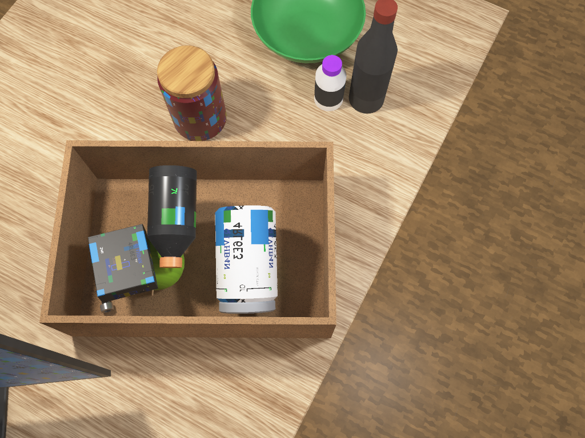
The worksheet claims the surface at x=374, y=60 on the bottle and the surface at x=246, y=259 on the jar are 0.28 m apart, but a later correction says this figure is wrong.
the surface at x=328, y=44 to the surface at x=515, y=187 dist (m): 0.923
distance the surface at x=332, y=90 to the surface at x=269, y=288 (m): 0.339
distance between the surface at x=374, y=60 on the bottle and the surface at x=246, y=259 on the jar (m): 0.342
